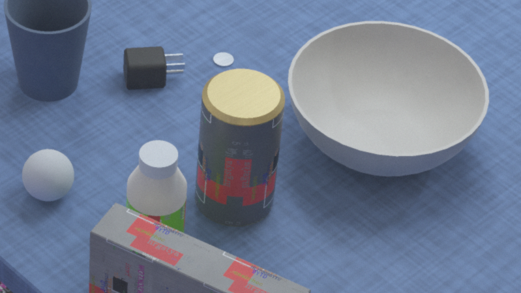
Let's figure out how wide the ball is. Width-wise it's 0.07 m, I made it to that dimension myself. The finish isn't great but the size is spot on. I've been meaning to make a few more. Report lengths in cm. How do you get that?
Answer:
Physical size ≈ 7.0 cm (your figure)
There's nothing to calculate: the width is 7.0 cm.
